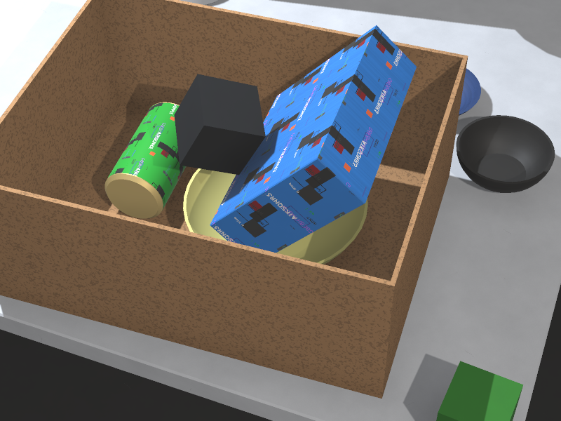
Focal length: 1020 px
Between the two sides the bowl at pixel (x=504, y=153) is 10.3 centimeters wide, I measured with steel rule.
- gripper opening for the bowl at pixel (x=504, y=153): 10.3 centimeters.
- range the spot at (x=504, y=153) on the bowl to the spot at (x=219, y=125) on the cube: 37.8 centimeters.
